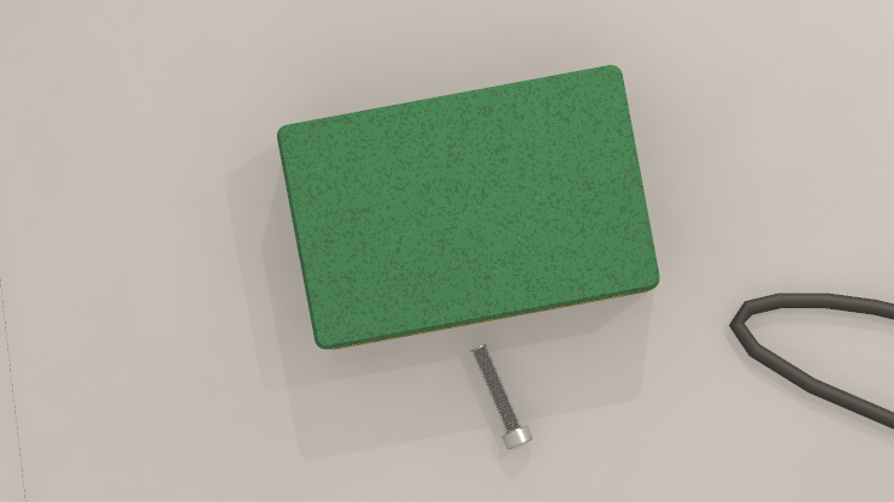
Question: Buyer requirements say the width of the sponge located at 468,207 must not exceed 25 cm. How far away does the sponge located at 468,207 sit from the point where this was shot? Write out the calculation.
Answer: Actual size ≈ 6.0 cm
Edges: (447, 96), (489, 321)
Size in pixels = √((489 − 447)² + (321 − 96)²) = 229 px
Focal length ≈ 2290 px
Distance from the camera = focal length × actual size ÷ size in pixels = 2290 × 6.0 ÷ 229 = 60.0 cm
